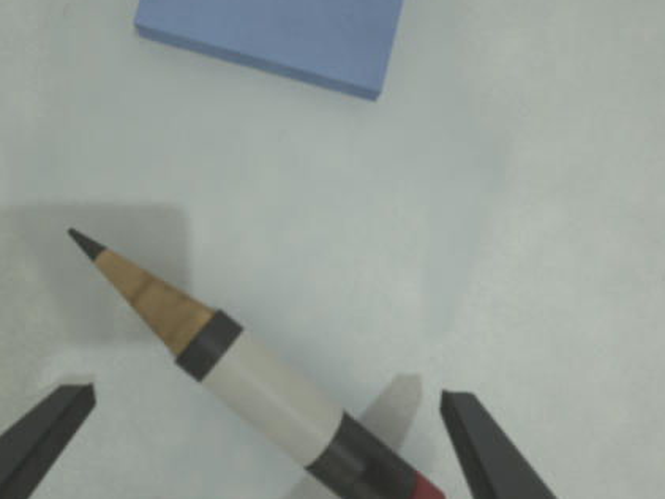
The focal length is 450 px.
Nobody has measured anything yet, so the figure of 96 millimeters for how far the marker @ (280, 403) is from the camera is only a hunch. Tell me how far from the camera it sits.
98 millimeters
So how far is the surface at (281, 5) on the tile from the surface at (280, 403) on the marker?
96 millimeters
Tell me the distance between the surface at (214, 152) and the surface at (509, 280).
85 millimeters
